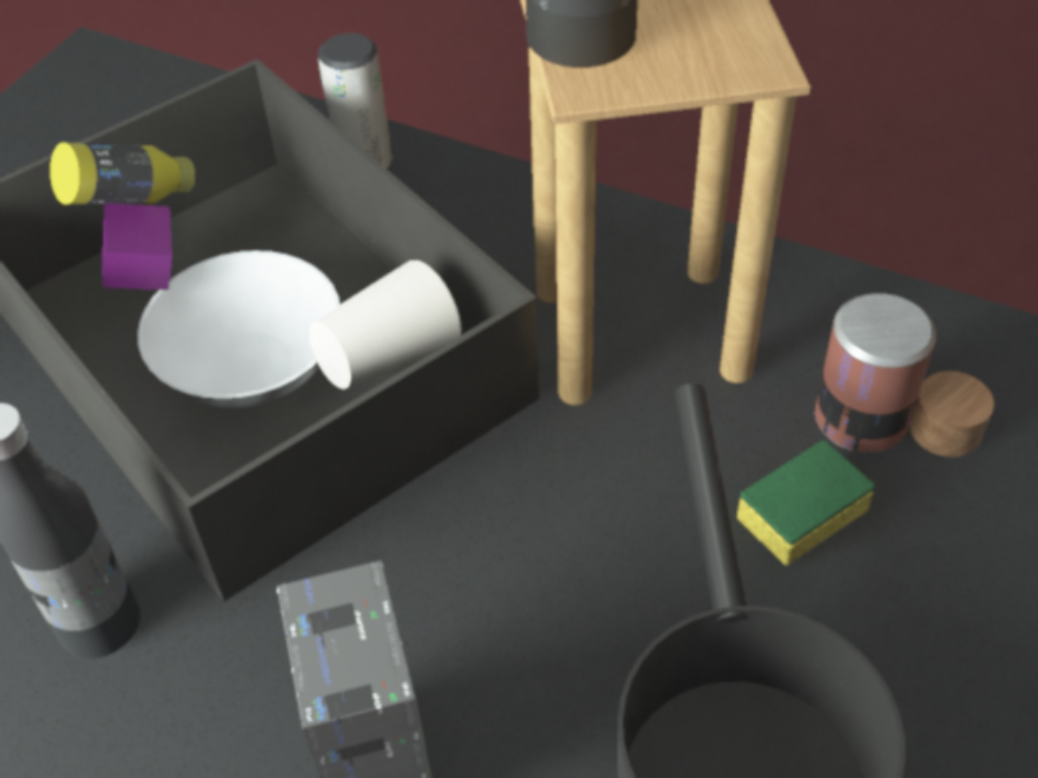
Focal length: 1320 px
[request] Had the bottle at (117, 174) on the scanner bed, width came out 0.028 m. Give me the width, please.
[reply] 0.028 m
